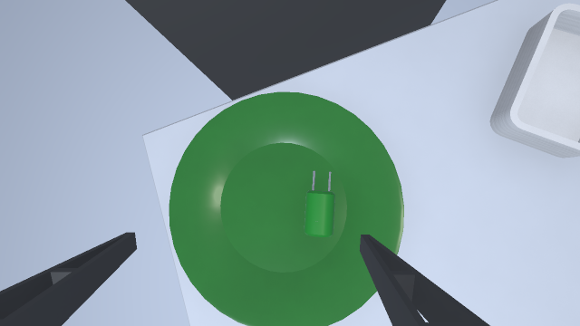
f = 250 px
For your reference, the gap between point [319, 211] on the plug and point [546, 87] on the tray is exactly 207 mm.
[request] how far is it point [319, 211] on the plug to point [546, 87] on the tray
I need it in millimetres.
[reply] It's 207 mm, as stated.
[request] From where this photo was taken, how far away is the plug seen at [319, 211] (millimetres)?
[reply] 190 mm.
